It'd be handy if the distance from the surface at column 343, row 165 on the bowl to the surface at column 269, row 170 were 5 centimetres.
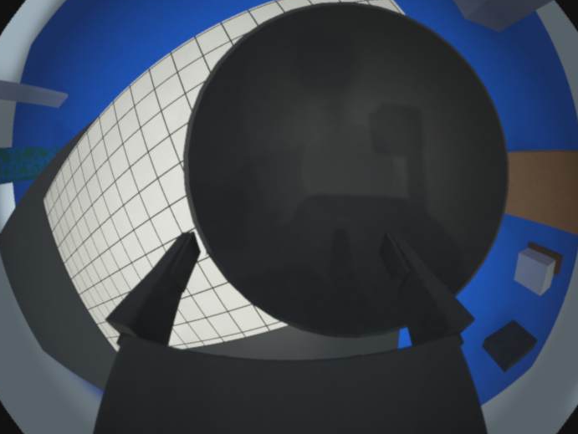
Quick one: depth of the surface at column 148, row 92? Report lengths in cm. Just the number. 16.3
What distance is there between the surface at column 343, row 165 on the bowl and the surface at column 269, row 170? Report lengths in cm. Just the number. 5.9
